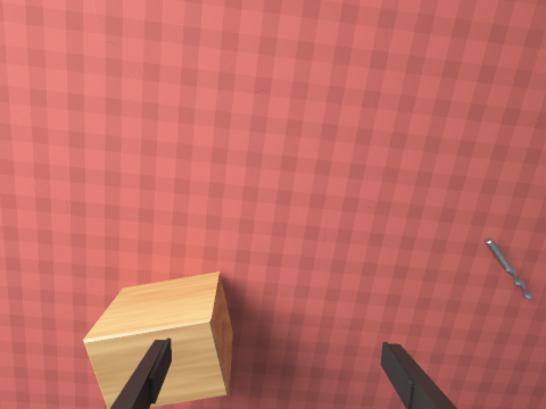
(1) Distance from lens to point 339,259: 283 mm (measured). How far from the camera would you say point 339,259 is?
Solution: Depth: 283 mm.
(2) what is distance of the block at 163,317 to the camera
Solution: Depth: 213 mm.
